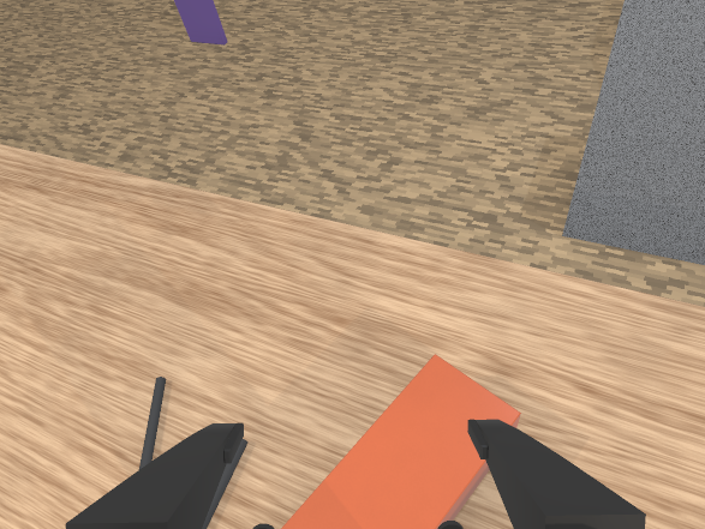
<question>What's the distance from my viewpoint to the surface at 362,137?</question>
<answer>77.6 inches</answer>
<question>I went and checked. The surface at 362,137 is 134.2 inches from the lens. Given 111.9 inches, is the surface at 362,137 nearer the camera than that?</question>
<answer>no</answer>
